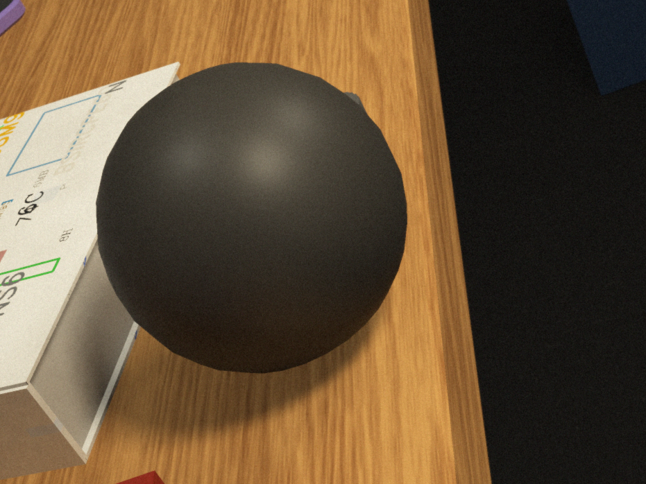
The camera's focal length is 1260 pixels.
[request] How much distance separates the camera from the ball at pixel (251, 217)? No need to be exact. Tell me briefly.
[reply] About 24 cm from the camera.
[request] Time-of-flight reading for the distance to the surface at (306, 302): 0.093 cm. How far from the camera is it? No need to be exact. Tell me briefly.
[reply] It looks closer to 25 cm, so I'd double-check that 0.093 cm.
